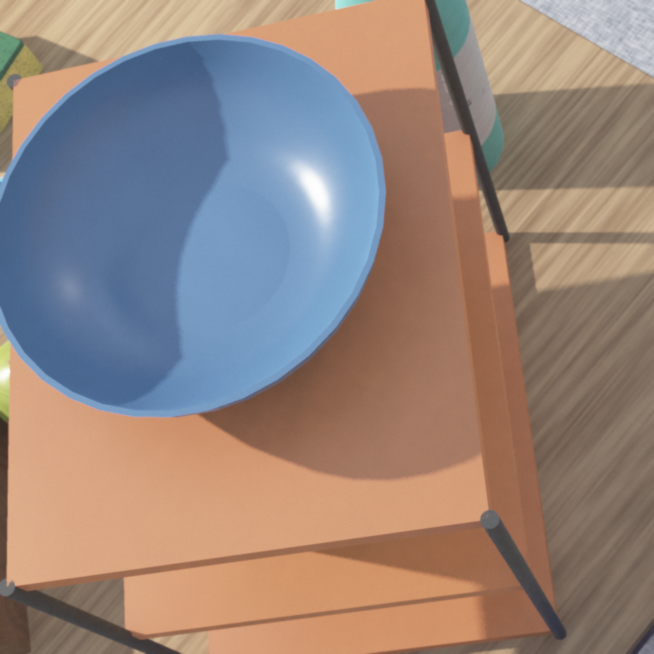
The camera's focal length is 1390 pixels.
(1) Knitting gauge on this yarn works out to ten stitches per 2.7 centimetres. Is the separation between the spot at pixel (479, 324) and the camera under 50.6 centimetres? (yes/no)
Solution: No.
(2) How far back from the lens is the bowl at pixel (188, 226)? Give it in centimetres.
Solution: 67.1 centimetres from the camera.
